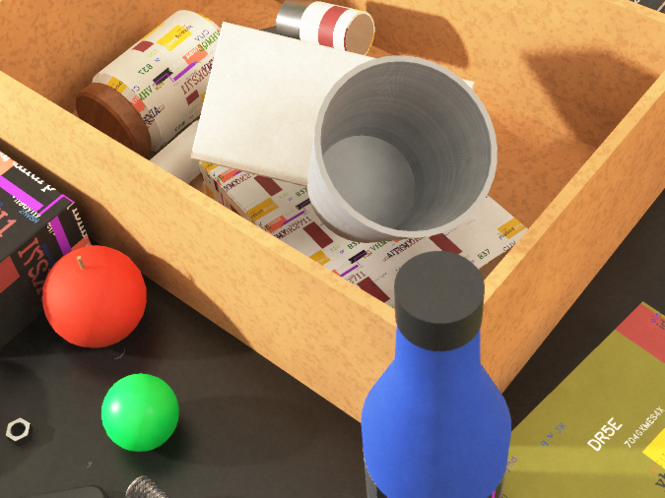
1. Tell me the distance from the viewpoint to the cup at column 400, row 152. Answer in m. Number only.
0.564
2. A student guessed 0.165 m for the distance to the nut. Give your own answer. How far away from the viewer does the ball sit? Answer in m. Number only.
0.548
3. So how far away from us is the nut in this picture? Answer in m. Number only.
0.583
